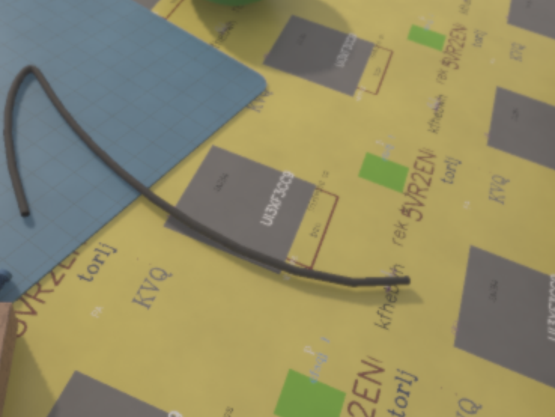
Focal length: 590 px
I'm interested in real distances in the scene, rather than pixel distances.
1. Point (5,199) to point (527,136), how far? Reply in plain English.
Between point (5,199) and point (527,136), the distance is 45.1 cm.
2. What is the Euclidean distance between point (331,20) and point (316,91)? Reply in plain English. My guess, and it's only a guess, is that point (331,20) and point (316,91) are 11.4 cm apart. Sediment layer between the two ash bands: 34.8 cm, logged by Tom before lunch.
Going straight from point (331,20) to point (316,91) covers 11.8 cm.
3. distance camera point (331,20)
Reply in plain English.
Point (331,20) is at a depth of 62.4 cm.
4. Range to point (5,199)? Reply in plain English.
Along the camera's viewing axis, point (5,199) is 39.8 cm out.
